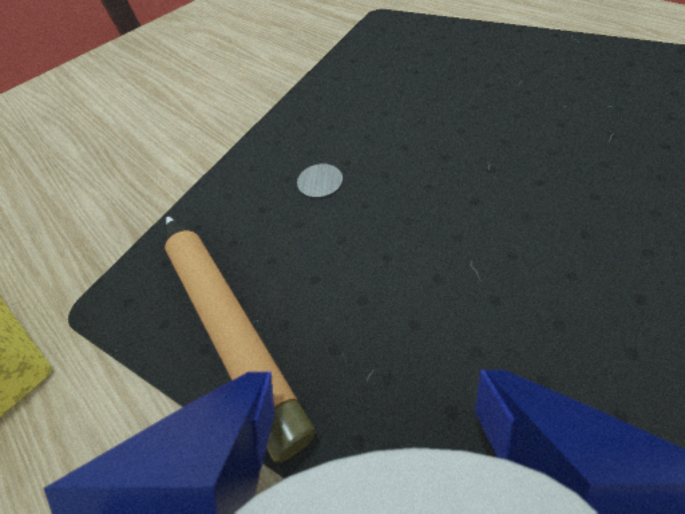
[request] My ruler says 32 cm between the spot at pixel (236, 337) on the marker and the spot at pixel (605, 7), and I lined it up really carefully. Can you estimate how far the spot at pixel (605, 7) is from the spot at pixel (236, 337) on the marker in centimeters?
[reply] 32 centimetres
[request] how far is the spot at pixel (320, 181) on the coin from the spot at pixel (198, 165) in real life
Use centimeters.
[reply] About 7.5 centimetres
